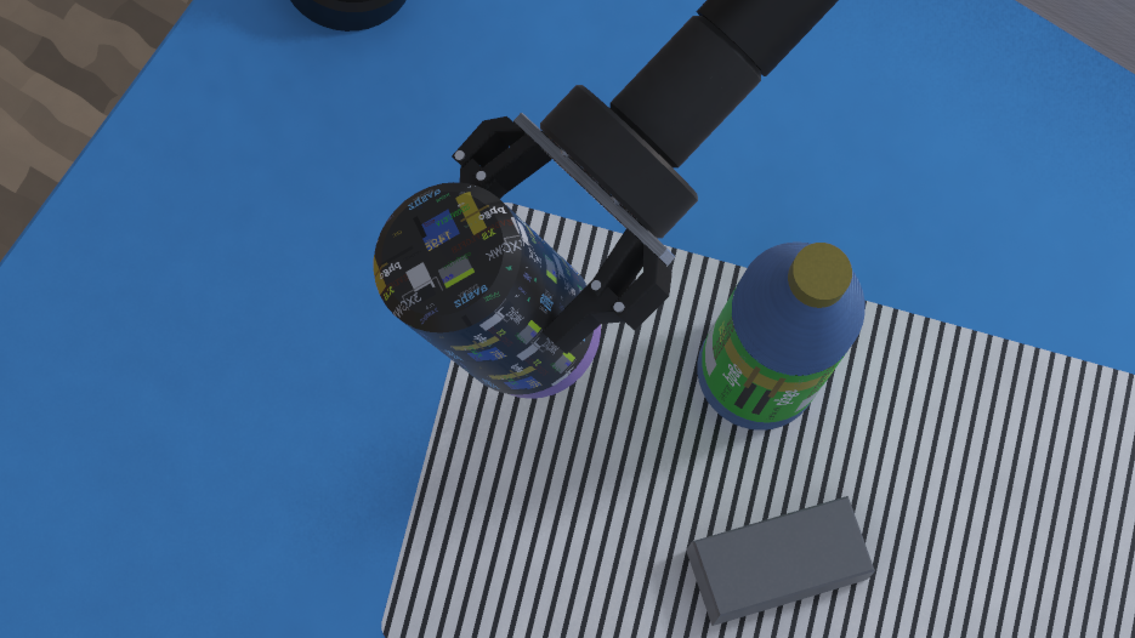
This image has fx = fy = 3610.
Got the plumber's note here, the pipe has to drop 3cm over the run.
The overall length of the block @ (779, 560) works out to 9cm.
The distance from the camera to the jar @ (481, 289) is 155cm.
